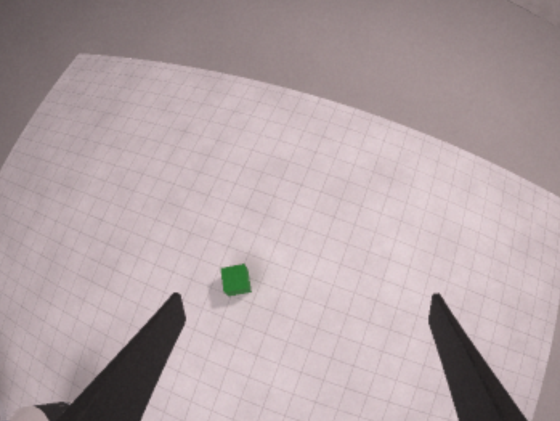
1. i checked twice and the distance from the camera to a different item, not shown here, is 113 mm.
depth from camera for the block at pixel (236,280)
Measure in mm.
Roughly 397 mm.
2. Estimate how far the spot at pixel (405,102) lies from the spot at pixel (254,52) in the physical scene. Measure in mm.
Looks like 633 mm.
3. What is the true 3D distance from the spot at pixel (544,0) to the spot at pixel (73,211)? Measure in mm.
2371 mm or so.
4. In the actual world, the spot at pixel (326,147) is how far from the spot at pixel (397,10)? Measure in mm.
The distance is about 1428 mm.
